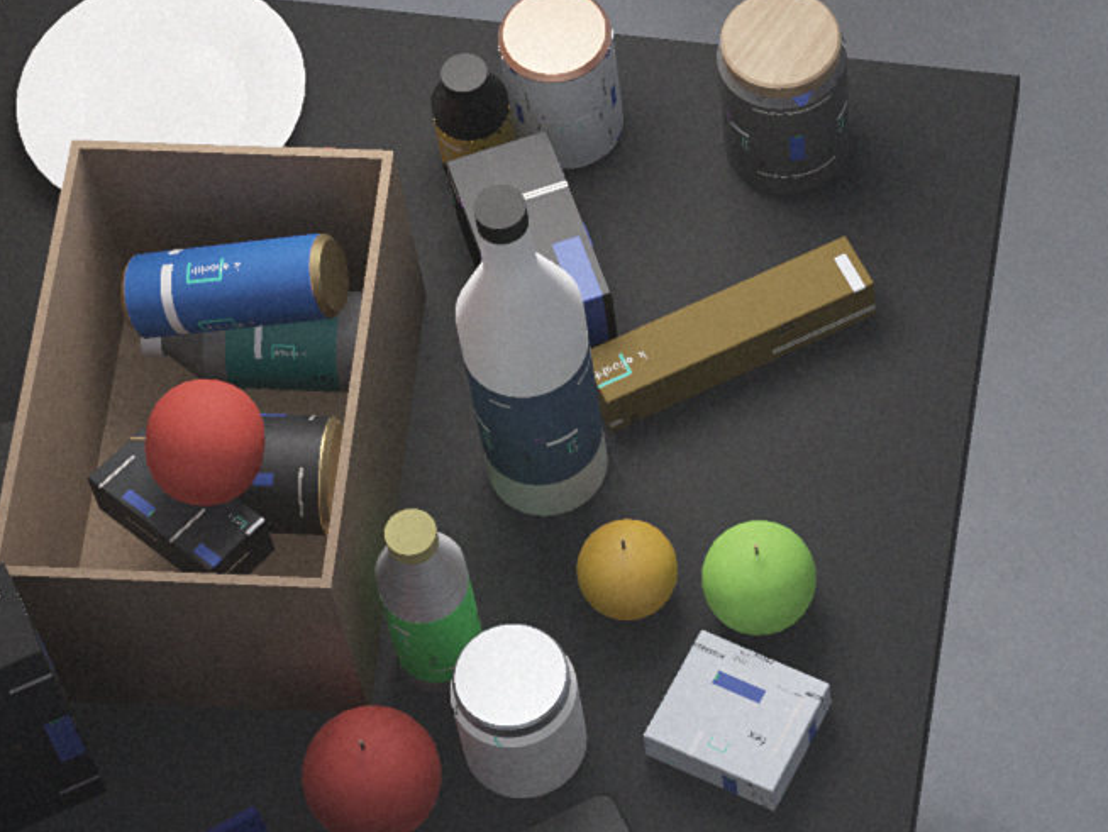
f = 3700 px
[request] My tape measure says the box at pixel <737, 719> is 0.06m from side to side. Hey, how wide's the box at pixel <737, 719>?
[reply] 0.06m
